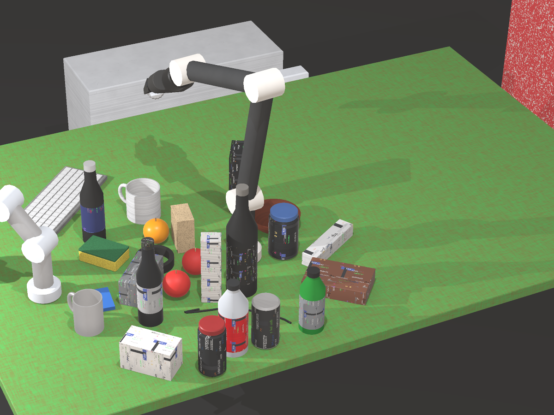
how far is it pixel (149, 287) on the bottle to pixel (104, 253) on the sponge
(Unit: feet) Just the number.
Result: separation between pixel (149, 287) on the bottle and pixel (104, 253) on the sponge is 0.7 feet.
0.7

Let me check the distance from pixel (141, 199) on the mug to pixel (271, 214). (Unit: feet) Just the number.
0.9

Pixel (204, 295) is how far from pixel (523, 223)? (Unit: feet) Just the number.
2.2

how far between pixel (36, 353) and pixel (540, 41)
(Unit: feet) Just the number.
6.6

